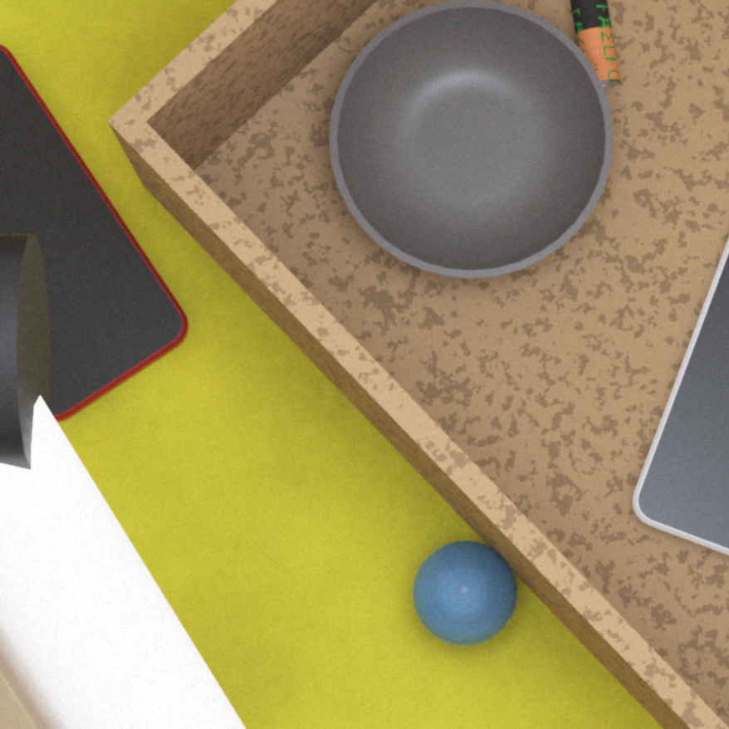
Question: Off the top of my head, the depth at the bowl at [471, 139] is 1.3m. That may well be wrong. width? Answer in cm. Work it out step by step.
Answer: Depth ≈ 126.0 cm
Edge pixels: (372, 40), (570, 237)
Span in the image = √((570 − 372)² + (237 − 40)²) = 279 px
Focal length ≈ 3310 px
Actual span = depth × span in the image / focal length = 126.0 × 279 / 3310 = 10.6 cm
